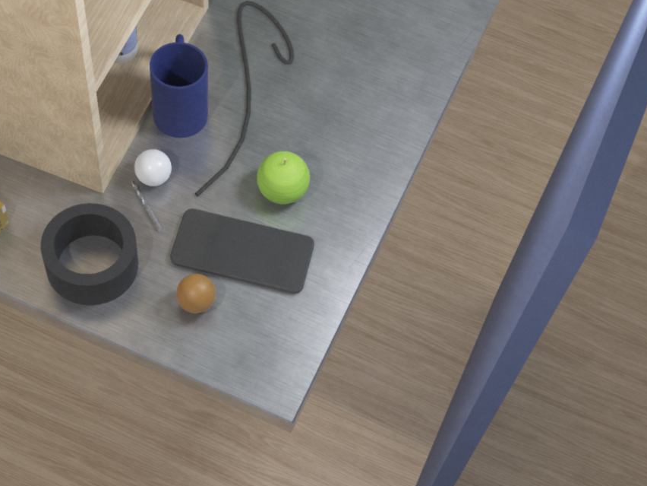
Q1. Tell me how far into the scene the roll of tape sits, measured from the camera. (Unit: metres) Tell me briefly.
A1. The camera is 1.36 metres from the roll of tape.

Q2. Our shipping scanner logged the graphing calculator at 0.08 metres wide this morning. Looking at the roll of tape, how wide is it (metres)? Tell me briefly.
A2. Something like 0.1 metres.

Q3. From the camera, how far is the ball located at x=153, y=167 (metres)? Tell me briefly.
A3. It's about 1.38 metres away.

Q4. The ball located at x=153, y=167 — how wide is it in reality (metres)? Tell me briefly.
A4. 0.04 metres, roughly.

